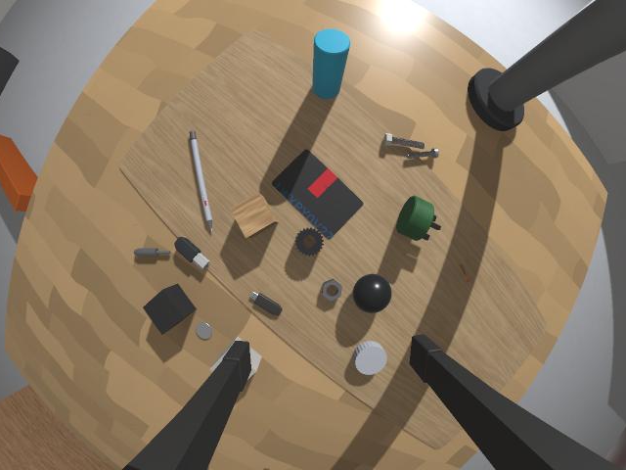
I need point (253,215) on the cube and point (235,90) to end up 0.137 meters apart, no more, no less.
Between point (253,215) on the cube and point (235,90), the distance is 0.159 meters.
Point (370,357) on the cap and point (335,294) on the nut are 0.081 meters apart.
